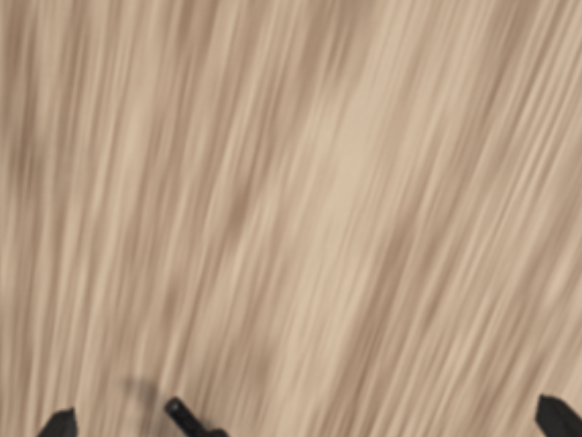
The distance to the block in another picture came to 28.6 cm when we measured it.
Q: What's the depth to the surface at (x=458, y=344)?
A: 18.5 cm from the camera.
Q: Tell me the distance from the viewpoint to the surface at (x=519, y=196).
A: 16.6 cm from the camera.
